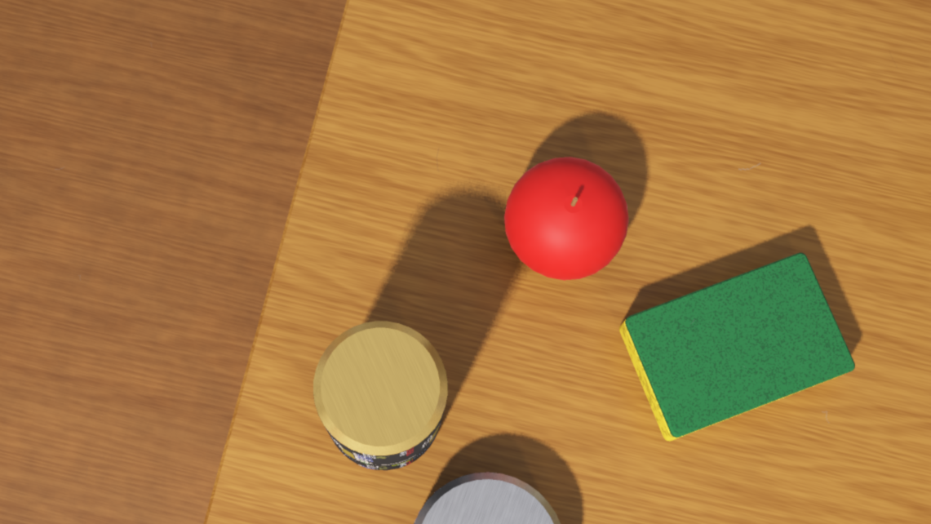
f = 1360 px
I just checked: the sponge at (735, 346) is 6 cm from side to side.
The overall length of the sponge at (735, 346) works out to 10 cm.
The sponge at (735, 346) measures 6 cm across.
